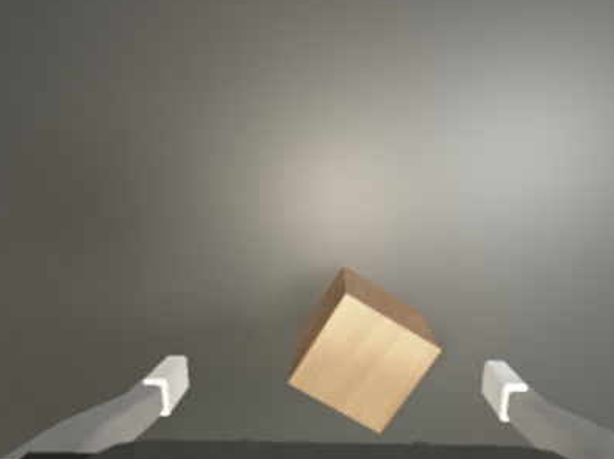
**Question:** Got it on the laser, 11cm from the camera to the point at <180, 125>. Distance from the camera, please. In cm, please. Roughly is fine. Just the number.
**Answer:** 11

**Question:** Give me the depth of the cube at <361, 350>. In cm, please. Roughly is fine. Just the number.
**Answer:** 9

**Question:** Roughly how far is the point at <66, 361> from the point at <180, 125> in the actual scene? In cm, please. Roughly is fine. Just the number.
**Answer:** 9

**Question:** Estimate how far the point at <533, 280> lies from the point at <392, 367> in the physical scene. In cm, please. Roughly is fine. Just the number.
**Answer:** 6

